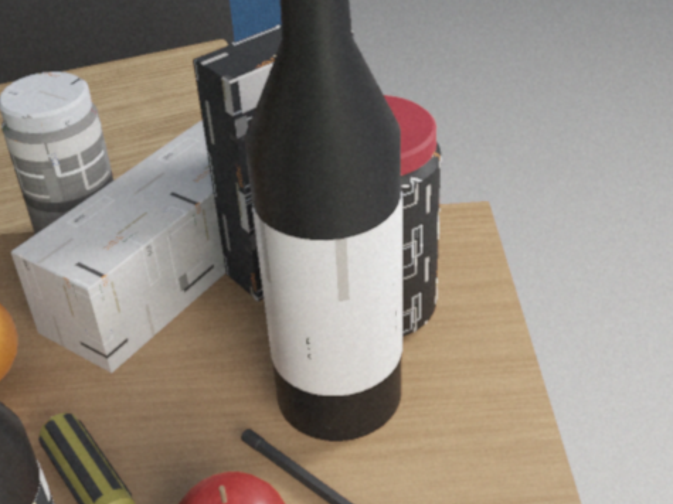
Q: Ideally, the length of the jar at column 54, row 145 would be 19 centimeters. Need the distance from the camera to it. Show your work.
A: Actual size ≈ 8.9 cm
Opposite edges: (35, 76), (76, 205)
Size in the image = √((76 - 35)² + (205 - 76)²) = 135 px
Focal length ≈ 930 px
Distance = focal length · actual size / size in the image = 930 · 8.9 / 135 = 61.3 cm
